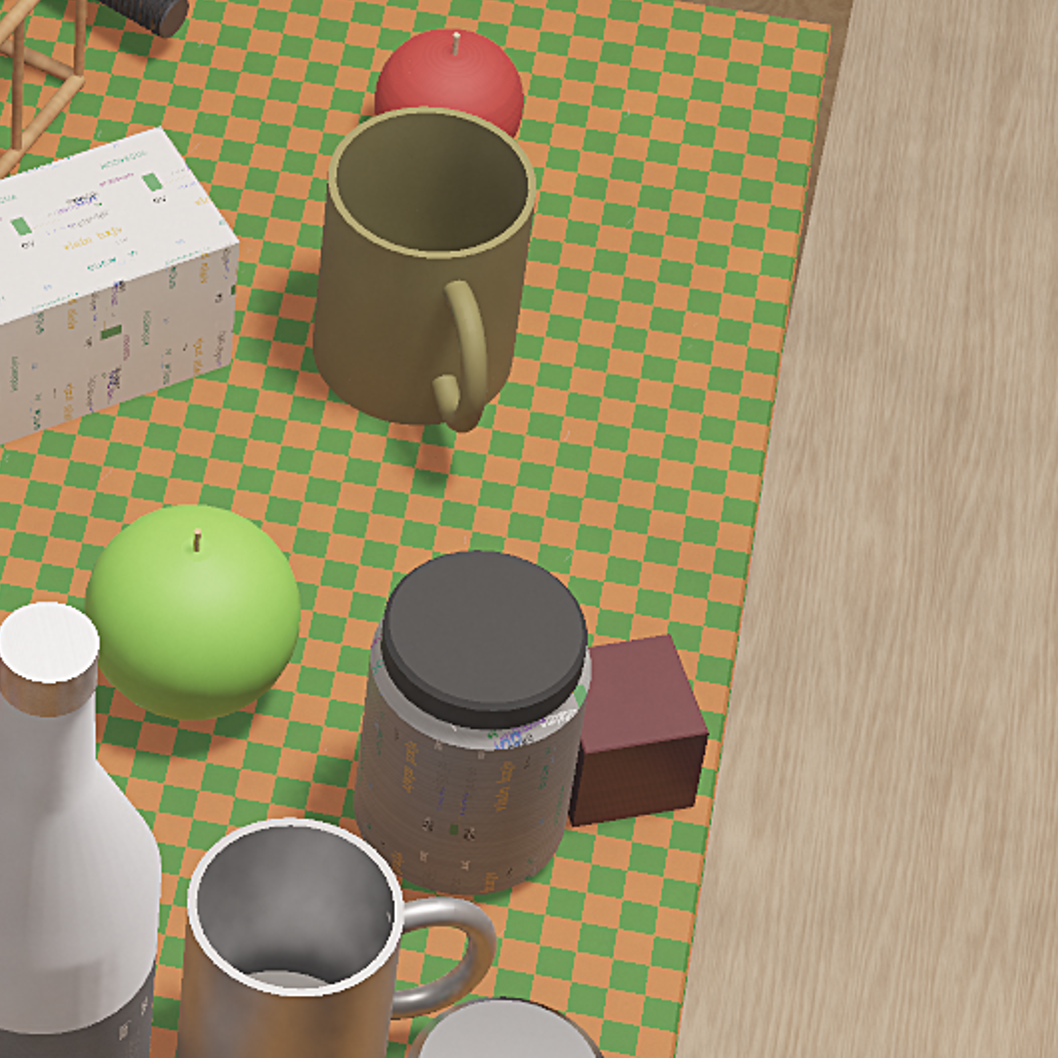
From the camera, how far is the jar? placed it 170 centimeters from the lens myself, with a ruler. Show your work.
Depth = 170.0 cm, as given
Answer: 170.0 cm
